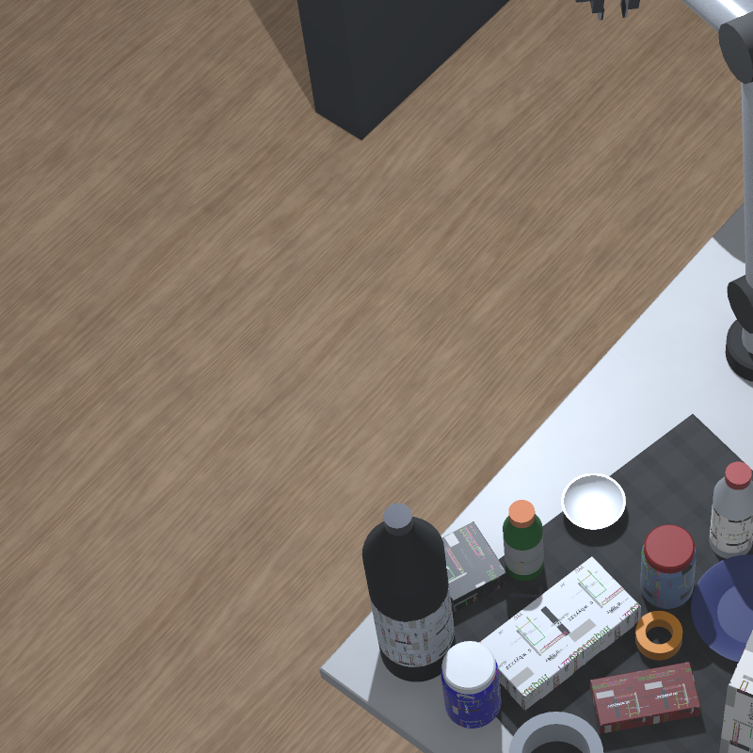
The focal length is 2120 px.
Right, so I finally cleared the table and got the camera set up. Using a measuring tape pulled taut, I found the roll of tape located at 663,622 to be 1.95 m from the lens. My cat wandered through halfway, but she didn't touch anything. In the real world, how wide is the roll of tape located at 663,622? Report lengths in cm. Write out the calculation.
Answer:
Depth ~ 195.0 cm (as stated)
Endpoints: (635, 635), (681, 635)
Size in the image = 681 - 635 = 46 px
Real size = depth * size in the image / focal length = 195.0 * 46 / 2120 = 4.2 cm
